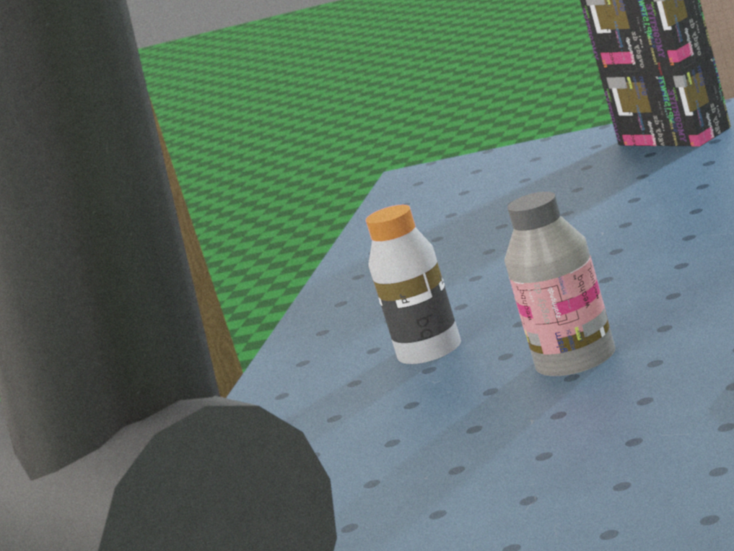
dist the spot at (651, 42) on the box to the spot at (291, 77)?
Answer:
about 370.8 cm
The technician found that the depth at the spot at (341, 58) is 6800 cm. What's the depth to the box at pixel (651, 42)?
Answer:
about 158.4 cm
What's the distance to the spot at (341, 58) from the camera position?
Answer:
It looks closer to 529.9 cm, so I'd double-check that 6800 cm.
